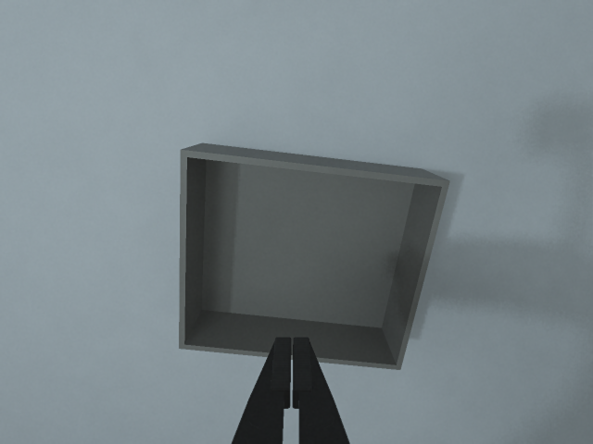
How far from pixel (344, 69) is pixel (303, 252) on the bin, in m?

0.154m

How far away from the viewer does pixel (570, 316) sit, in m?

0.322m

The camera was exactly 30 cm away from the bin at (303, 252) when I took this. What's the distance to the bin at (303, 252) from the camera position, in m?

0.3m

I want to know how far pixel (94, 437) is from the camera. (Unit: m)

0.374m

